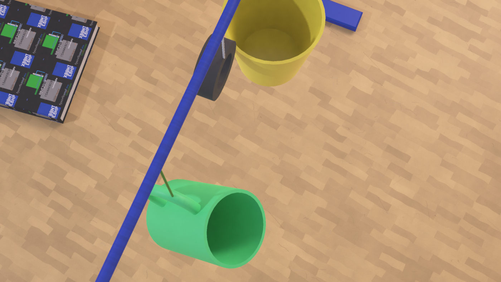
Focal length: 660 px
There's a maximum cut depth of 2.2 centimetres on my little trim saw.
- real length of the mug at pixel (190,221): 11 centimetres
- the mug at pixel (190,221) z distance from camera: 55.6 centimetres
